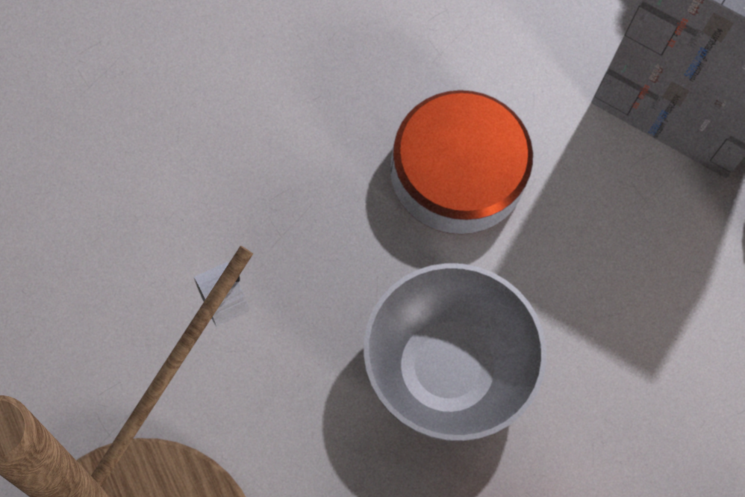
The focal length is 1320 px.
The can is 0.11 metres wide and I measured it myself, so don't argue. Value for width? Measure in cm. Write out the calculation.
True span = 11.0 cm (as stated)
No estimate is needed, so the answer is 11.0 cm.
